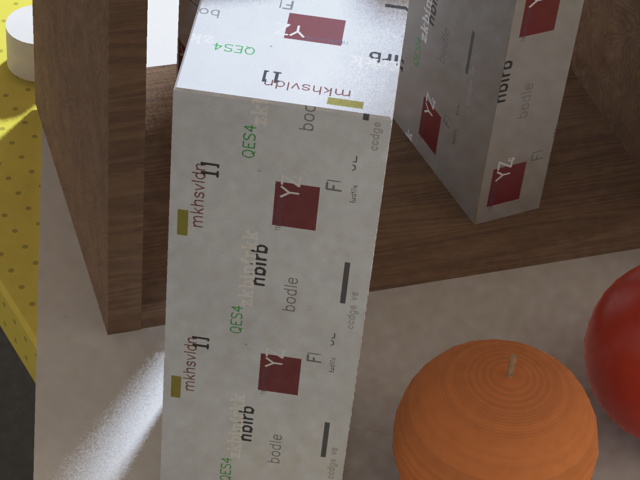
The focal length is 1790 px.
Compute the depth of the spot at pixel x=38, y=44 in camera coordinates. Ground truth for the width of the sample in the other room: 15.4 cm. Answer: 83.4 cm
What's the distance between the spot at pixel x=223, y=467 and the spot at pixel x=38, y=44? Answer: 25 cm
